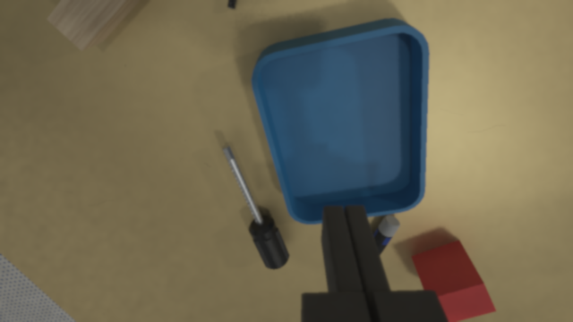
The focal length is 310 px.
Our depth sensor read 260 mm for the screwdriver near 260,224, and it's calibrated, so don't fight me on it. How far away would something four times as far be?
1040 mm.
